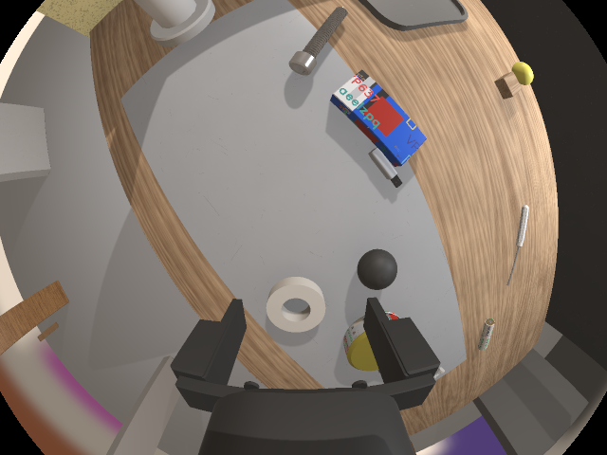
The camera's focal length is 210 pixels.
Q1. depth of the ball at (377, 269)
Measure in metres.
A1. 0.191

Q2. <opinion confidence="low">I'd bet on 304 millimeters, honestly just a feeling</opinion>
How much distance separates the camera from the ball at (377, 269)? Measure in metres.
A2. 0.191

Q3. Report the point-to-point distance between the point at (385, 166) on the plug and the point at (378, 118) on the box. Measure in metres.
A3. 0.049

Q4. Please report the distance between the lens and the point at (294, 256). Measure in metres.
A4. 0.228

